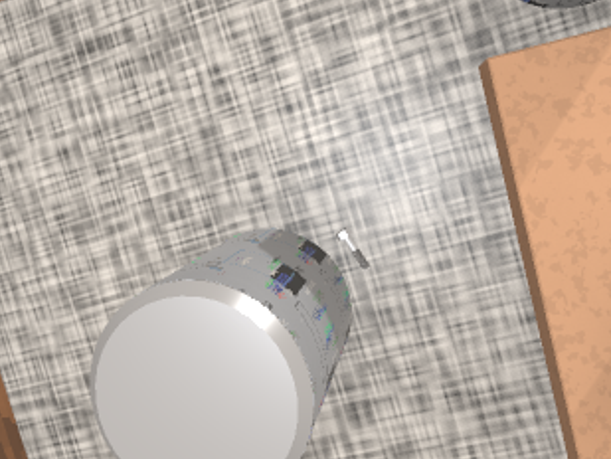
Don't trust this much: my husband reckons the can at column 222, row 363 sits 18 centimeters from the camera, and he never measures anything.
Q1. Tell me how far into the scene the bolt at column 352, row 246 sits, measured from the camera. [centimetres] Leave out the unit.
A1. 30.7

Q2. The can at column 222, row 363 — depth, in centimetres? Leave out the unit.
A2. 21.3

